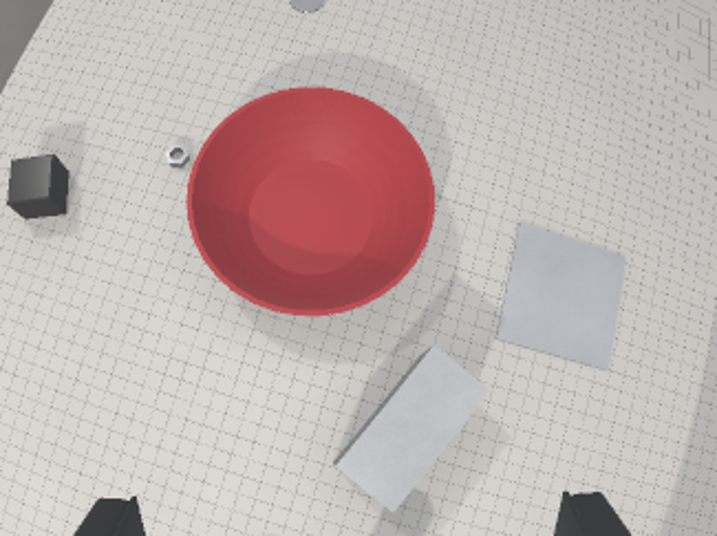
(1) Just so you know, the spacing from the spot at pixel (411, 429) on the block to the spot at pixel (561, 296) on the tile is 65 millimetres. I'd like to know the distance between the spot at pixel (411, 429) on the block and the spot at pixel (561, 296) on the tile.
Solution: 65 millimetres
